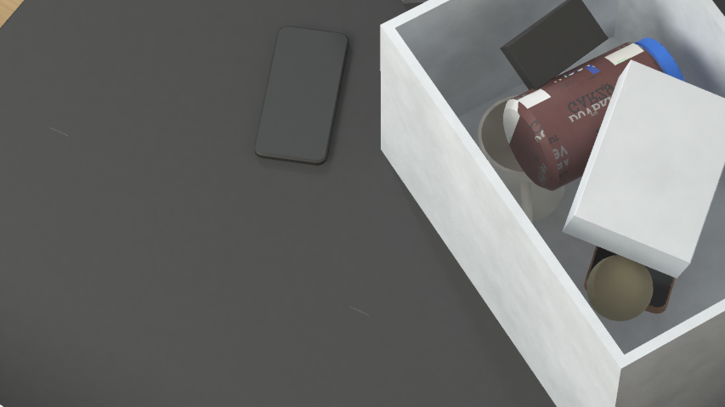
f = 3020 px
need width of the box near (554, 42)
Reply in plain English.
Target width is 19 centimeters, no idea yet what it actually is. 5 centimeters or so.
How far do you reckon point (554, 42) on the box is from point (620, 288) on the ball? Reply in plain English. ~23 centimeters
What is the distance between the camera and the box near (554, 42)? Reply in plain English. Roughly 263 centimeters from the viewpoint.
